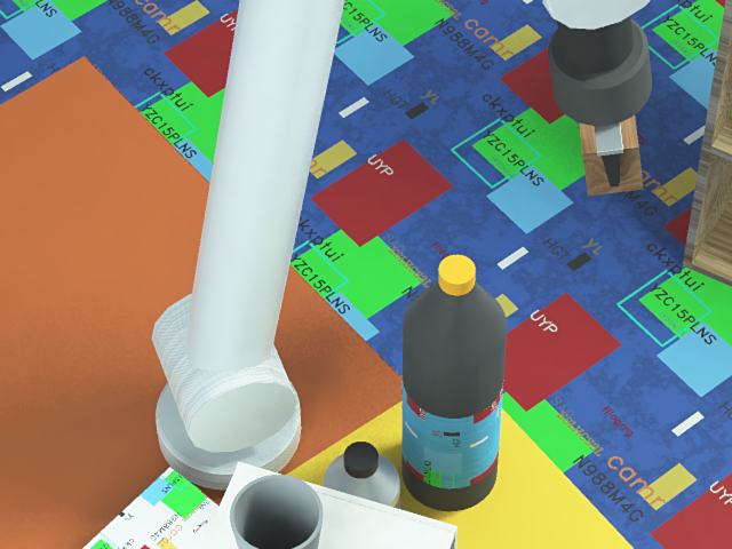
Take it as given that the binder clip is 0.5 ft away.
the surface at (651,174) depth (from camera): 11.8 ft.
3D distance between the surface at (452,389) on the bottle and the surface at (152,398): 1.2 ft.
